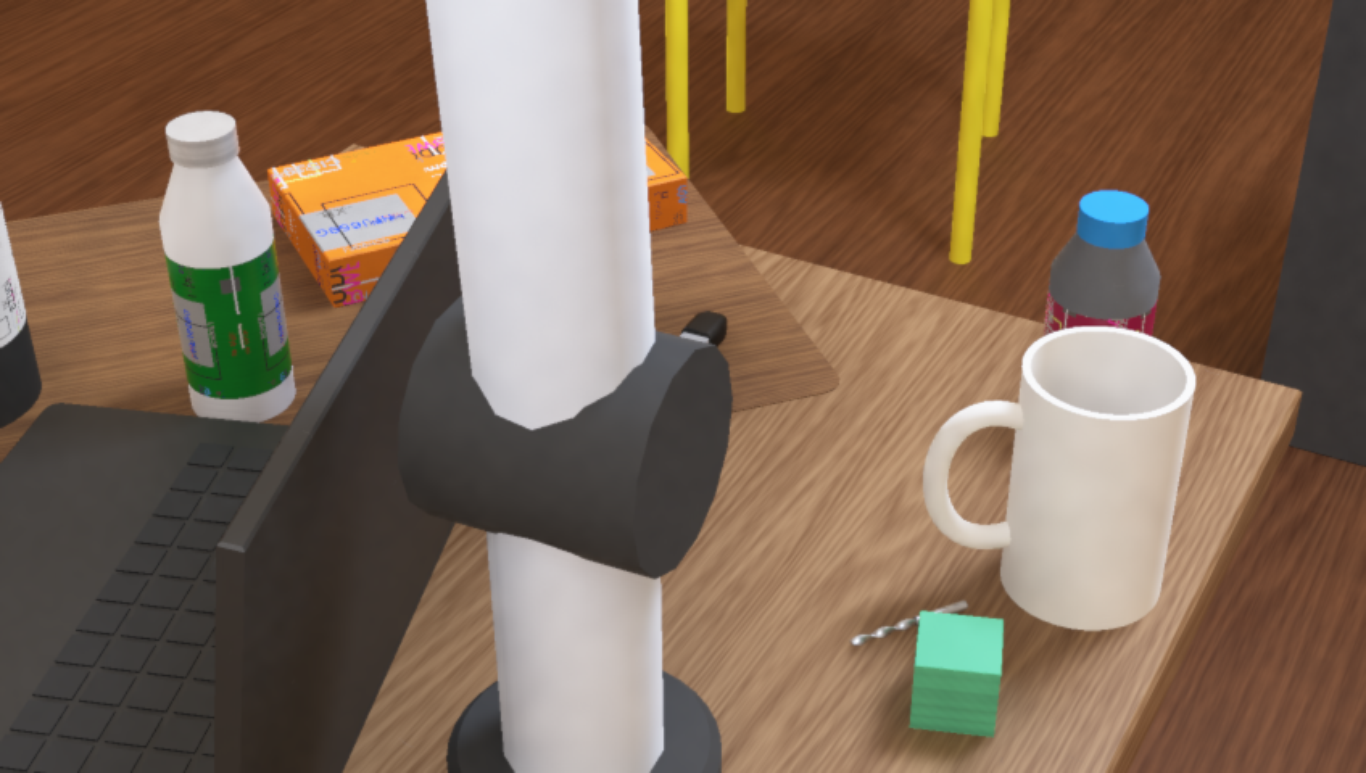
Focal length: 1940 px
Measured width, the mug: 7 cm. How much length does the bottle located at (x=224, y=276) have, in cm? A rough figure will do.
About 11 cm.
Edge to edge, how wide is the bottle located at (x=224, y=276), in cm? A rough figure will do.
About 3 cm.
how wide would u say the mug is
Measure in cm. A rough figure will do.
7 cm.
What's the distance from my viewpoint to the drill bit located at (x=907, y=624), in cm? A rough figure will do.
About 56 cm.
